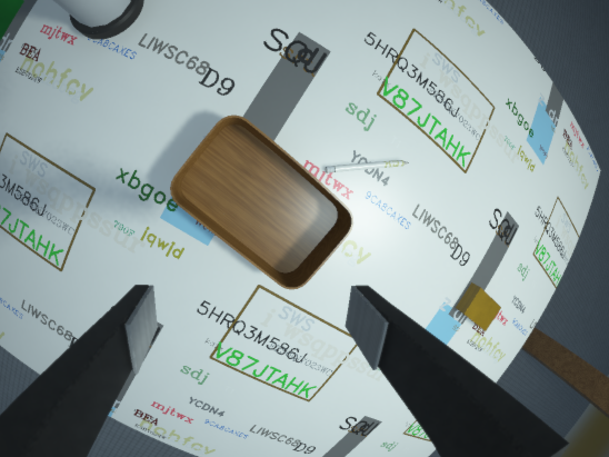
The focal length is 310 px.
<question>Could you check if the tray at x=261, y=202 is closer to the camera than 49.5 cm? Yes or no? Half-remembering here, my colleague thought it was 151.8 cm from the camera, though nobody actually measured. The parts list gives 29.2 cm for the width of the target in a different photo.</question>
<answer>Yes</answer>
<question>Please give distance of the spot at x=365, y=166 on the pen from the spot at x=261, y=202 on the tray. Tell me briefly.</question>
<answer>Approximately 12.2 cm.</answer>
